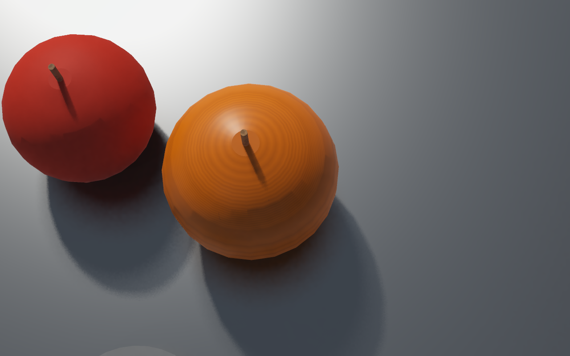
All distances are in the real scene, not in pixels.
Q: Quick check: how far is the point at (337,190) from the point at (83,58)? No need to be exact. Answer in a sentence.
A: Taking depth into account, the point at (337,190) and the point at (83,58) are 12 cm apart.
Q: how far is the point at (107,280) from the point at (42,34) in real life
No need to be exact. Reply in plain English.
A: Straight-line distance, the point at (42,34) to the point at (107,280): 13 cm.
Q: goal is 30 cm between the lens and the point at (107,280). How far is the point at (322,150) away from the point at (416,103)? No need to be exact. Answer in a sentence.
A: The segment joining the point at (322,150) and the point at (416,103) has a length of 8 cm.
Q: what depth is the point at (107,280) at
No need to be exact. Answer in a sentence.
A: The camera sees the point at (107,280) at a depth of 31 cm.
